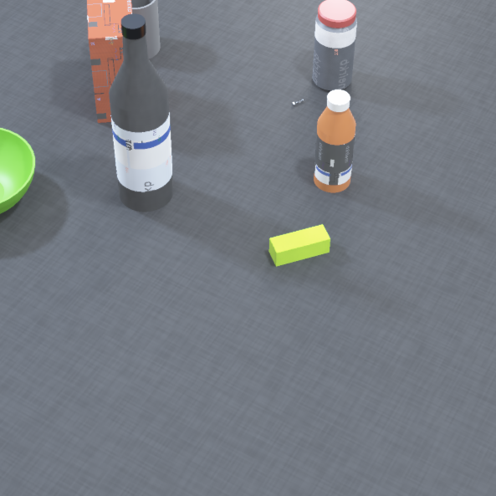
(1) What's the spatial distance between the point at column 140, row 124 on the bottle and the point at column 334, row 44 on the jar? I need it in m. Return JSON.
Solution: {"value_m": 0.37}
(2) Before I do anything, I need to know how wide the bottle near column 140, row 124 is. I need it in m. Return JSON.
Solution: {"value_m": 0.07}
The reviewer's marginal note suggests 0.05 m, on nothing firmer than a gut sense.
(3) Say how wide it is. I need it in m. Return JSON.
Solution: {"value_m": 0.07}
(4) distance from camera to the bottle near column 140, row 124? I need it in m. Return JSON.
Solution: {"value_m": 1.52}
